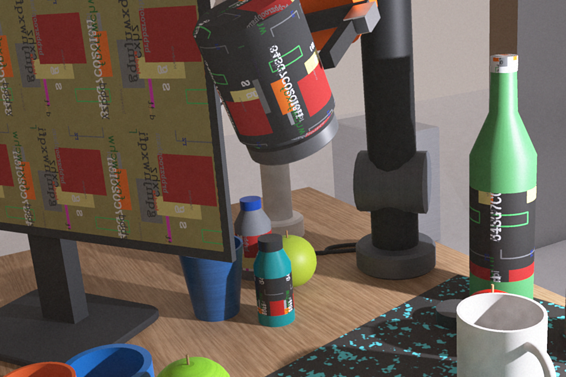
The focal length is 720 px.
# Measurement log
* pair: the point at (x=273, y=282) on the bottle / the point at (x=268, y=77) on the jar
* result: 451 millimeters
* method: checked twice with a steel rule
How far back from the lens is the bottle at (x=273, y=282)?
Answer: ~937 millimeters
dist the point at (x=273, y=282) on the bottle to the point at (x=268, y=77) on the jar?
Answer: 451 millimeters
